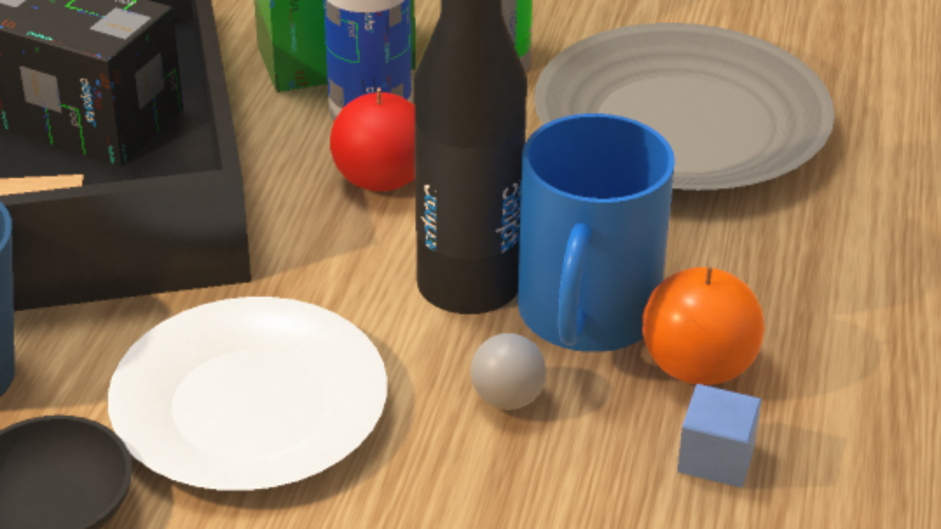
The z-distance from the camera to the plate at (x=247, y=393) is 37 inches.
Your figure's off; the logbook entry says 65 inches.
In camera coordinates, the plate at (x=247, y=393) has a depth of 65 inches.
